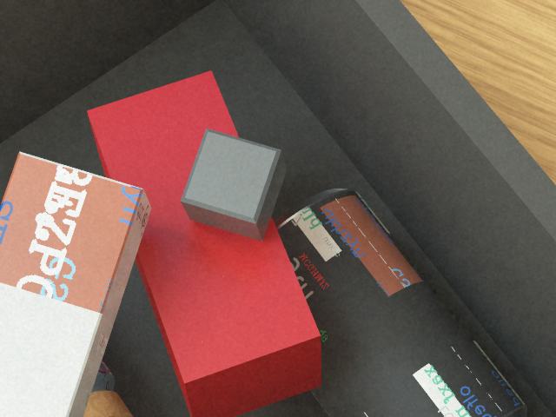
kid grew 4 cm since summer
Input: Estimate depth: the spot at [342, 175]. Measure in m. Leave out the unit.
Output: 0.667
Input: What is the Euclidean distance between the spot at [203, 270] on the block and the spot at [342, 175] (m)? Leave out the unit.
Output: 0.147
